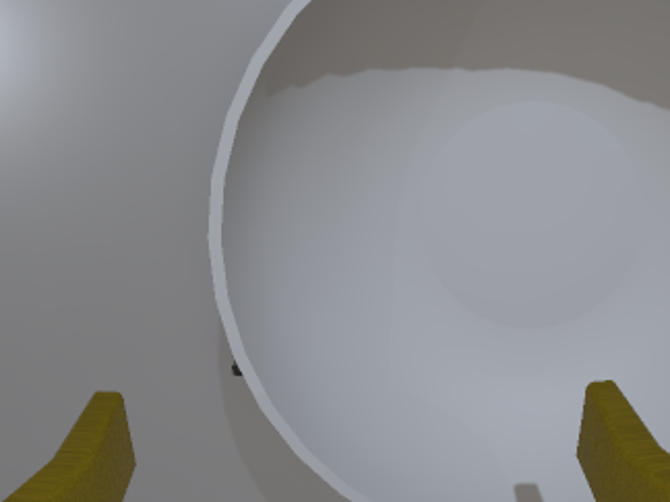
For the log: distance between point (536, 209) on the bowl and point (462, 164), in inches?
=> 1 inch
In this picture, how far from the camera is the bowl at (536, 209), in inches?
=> 8.4 inches
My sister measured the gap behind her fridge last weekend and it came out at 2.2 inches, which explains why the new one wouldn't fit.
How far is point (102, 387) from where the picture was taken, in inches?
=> 9.3 inches
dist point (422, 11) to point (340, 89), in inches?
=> 1.2 inches
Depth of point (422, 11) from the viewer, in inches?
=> 7.6 inches
